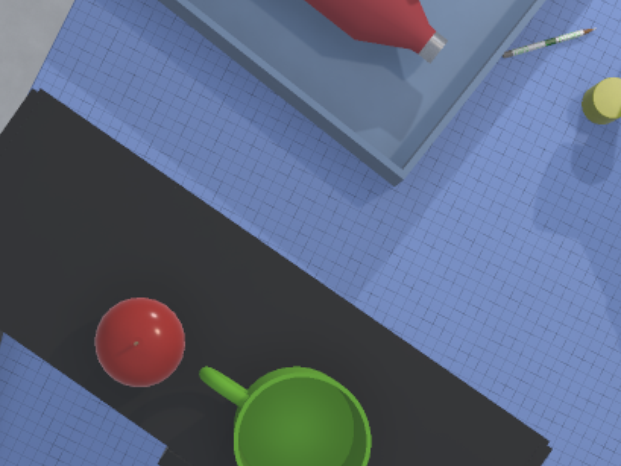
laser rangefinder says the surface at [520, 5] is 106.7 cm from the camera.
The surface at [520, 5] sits 106.7 cm from the camera.
